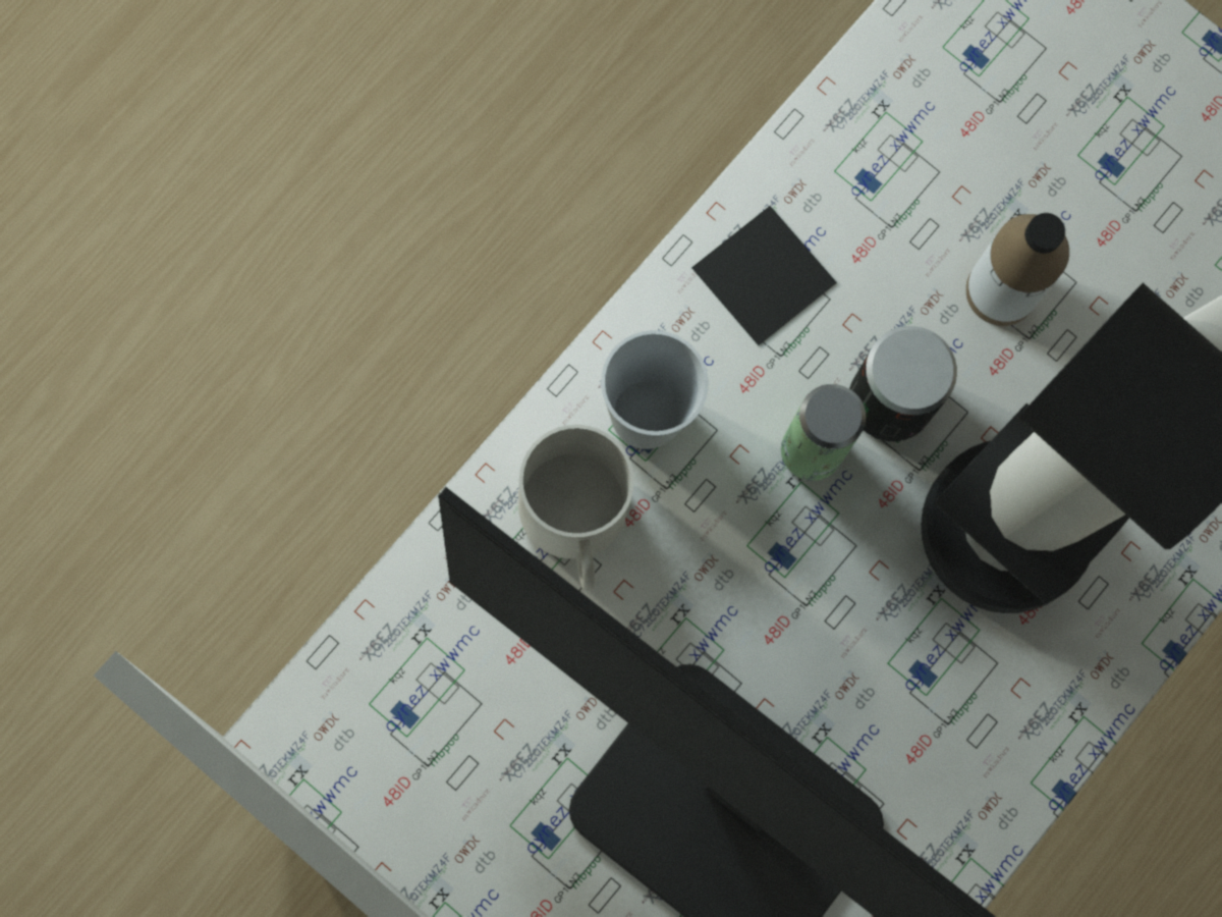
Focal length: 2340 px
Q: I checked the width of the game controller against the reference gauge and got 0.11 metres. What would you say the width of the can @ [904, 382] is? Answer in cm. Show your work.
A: Distance ≈ 188.2 cm
Edges: (865, 359), (939, 408)
Size in the image = √((939 - 865)² + (408 - 359)²) = 89 px
Physical size = distance · size in the image / focal length = 188.2 · 89 / 2340 = 7.2 cm
